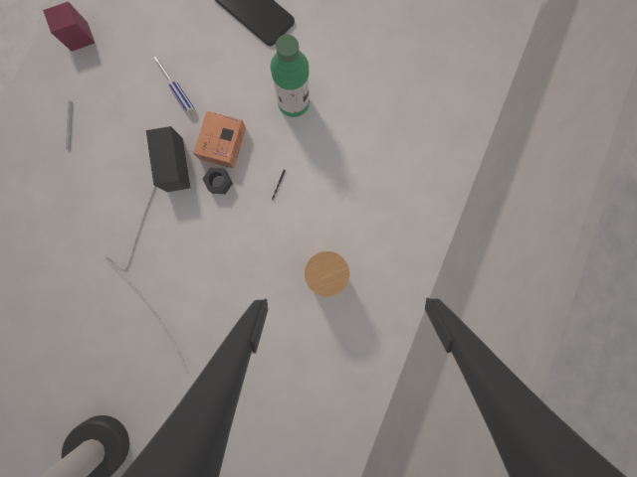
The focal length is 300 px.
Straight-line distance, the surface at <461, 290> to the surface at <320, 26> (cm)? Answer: 58.3
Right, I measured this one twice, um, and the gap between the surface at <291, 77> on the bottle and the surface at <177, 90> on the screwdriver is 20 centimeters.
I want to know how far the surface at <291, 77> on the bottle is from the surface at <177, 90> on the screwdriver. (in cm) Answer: 20
